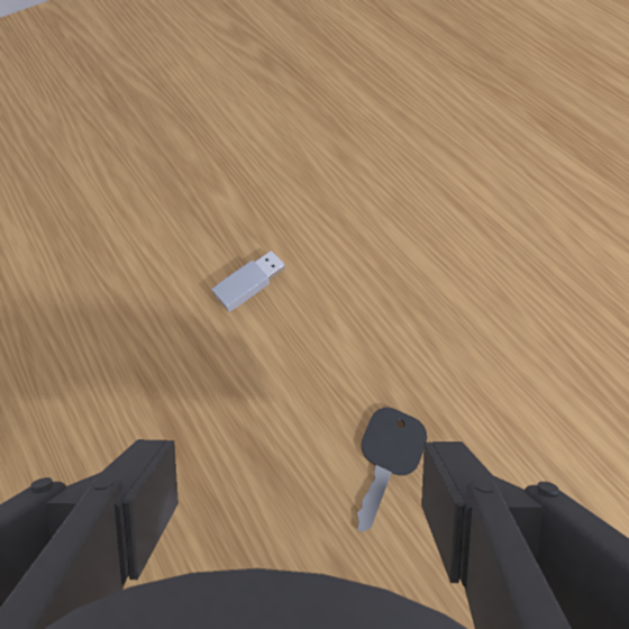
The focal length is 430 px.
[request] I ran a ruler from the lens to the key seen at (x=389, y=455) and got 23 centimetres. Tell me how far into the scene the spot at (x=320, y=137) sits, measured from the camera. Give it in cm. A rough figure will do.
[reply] 34 centimetres
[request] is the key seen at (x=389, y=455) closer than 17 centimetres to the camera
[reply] no
